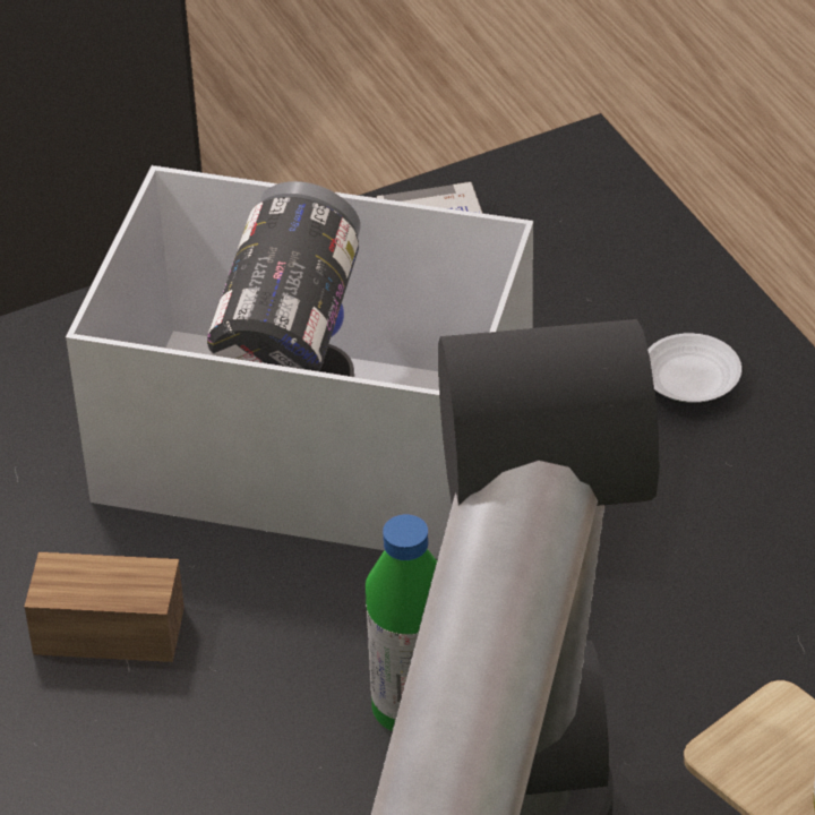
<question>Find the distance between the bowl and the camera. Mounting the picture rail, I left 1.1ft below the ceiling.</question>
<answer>Its depth is about 7.4ft.</answer>
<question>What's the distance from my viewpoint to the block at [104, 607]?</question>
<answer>Estimated at 6.6ft.</answer>
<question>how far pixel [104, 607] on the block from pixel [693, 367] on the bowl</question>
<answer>They're about 1.7ft apart.</answer>
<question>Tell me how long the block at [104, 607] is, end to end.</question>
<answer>I'd put the block at [104, 607] at 0.4ft.</answer>
